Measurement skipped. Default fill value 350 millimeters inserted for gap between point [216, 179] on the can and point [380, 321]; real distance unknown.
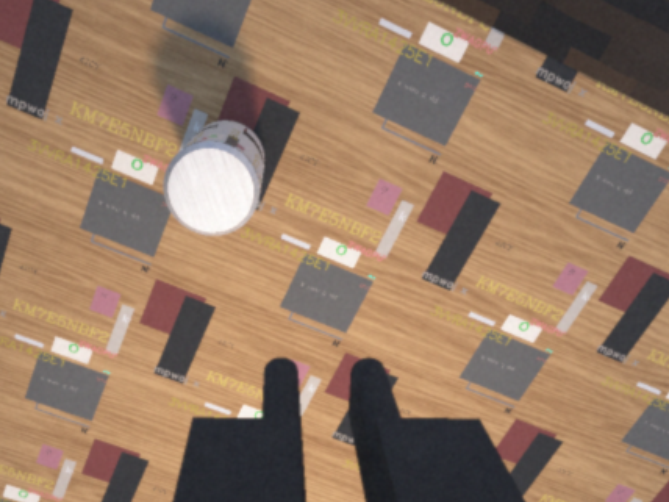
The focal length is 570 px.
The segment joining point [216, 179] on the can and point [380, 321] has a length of 251 millimeters.
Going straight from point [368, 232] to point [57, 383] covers 349 millimeters.
